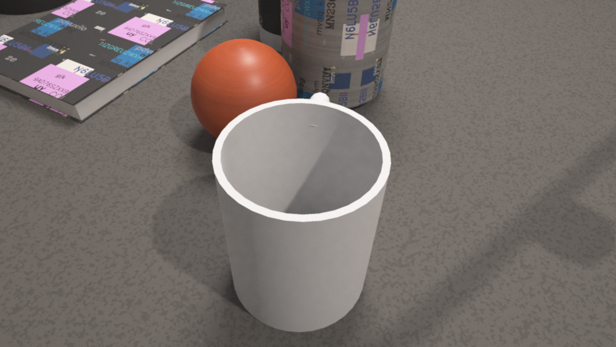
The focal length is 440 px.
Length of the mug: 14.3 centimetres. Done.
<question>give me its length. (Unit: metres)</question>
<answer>It's 0.143 metres, as stated.</answer>
